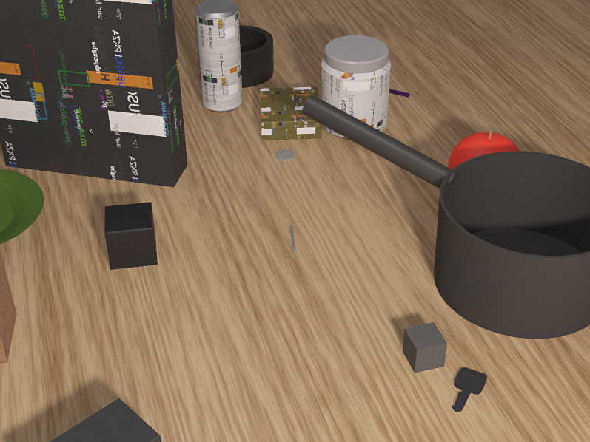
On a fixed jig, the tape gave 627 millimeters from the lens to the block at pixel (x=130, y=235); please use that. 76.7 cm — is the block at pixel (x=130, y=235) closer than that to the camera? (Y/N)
Y

